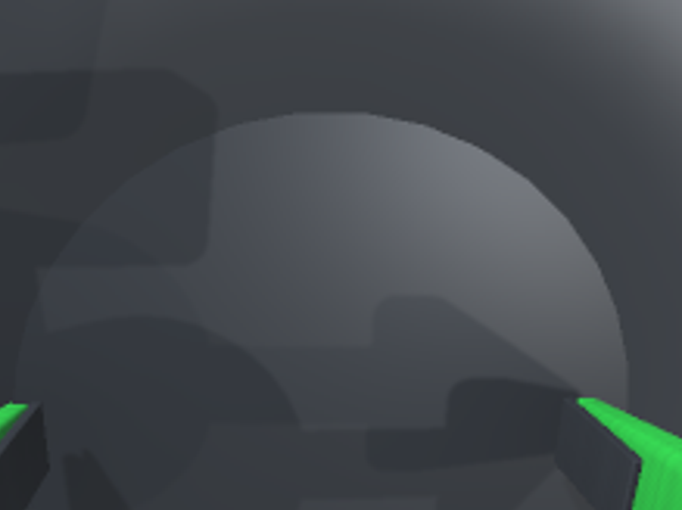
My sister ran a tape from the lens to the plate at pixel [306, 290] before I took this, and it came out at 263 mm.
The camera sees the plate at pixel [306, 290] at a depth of 263 mm.
